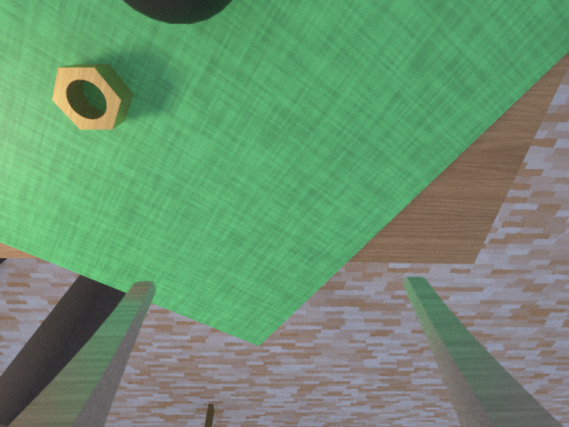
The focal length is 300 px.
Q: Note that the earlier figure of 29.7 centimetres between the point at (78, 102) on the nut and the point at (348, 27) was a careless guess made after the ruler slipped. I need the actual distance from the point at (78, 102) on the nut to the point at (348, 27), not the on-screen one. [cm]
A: Roughly 15.7 centimetres in a straight line.
